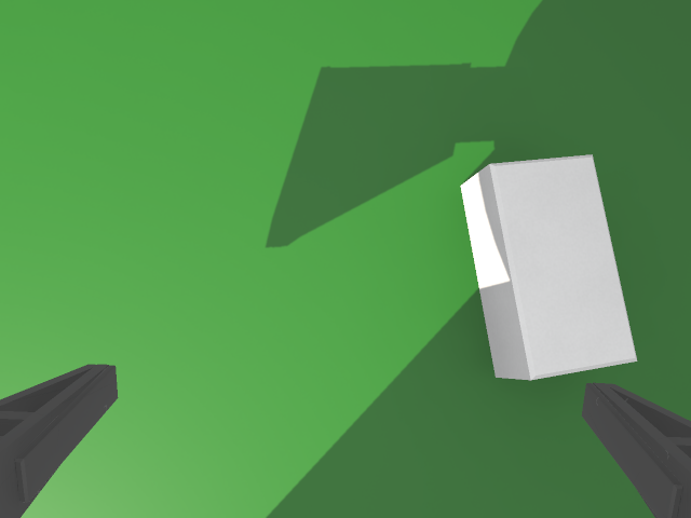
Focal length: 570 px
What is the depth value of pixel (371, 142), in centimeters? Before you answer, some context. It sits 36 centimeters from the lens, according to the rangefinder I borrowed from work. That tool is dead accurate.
36 cm
